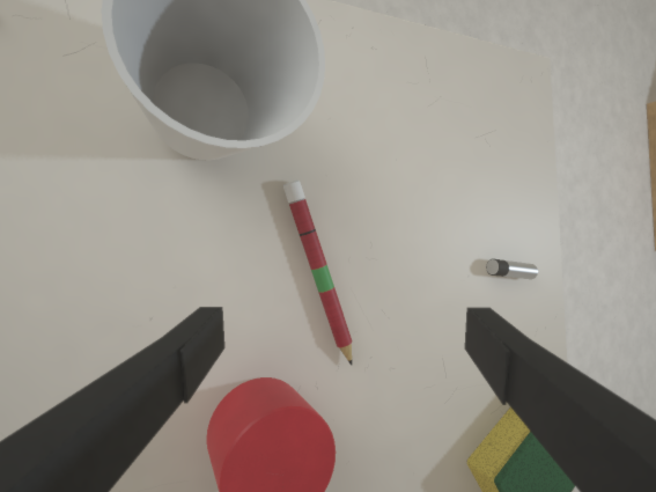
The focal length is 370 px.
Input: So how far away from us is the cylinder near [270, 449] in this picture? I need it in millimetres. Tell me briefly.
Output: 189 millimeters from the camera.
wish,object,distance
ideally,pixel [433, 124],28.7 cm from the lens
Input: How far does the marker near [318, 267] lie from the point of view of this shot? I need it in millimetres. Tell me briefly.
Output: Maybe 242 millimeters.
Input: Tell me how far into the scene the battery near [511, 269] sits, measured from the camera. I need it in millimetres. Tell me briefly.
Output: Somewhere near 314 millimeters.
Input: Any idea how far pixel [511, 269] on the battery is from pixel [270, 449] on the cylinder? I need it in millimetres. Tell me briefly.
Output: I'd say 238 millimeters.
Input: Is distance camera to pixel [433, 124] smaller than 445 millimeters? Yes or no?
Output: Yes
